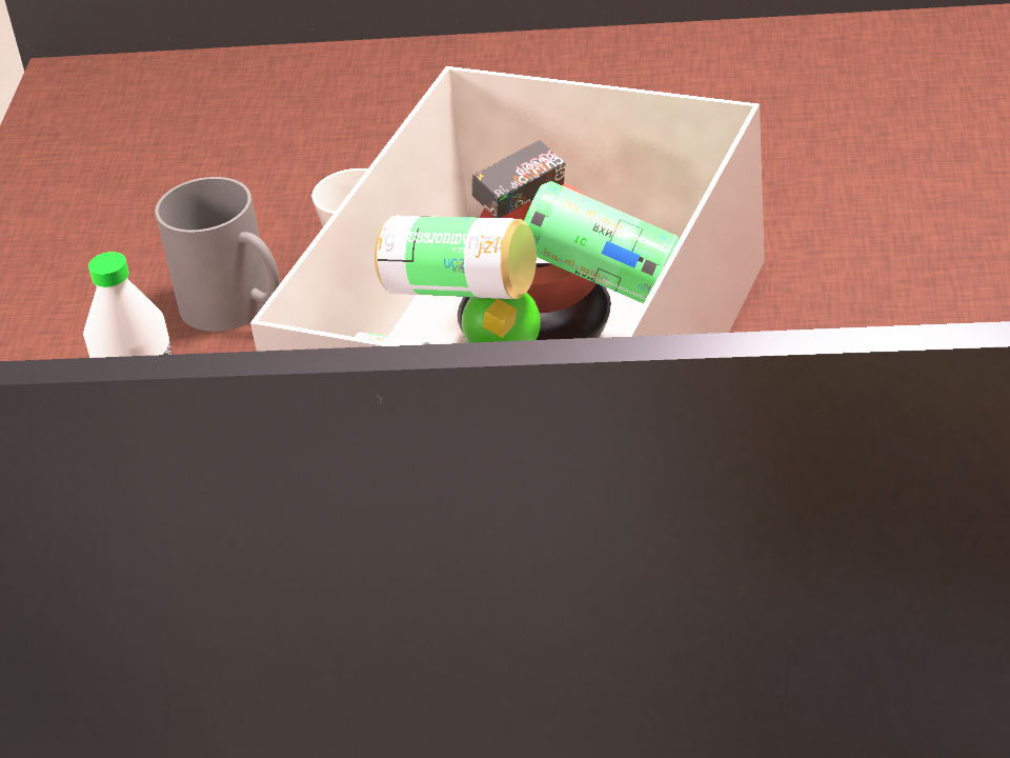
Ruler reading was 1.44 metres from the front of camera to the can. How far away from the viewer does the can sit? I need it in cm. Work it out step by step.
Depth ≈ 144.0 cm (your figure)
No estimate is needed, so the answer is 144.0 cm.
